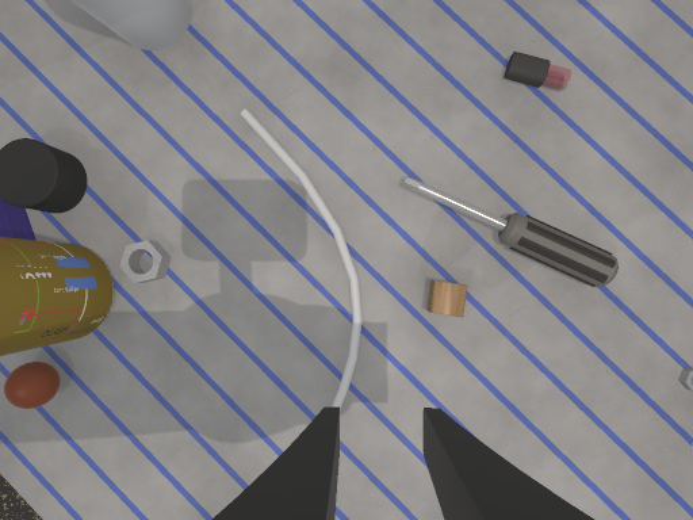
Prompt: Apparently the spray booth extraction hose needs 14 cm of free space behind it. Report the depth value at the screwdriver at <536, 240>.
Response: approximately 26.1 cm

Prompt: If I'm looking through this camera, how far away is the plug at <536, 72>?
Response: approximately 27.3 cm

